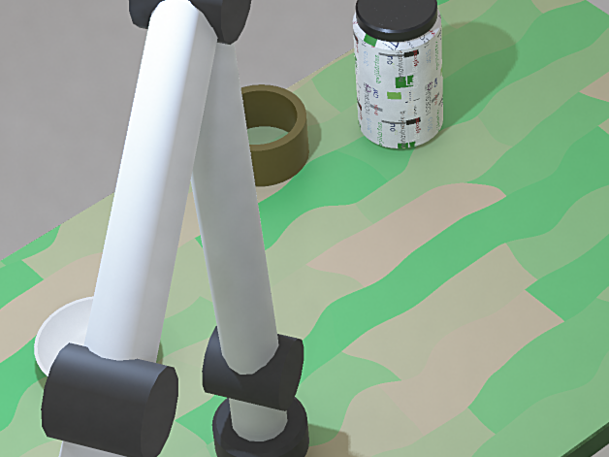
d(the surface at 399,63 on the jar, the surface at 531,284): 0.8ft
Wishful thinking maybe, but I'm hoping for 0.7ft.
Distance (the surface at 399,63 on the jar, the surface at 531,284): 0.8ft
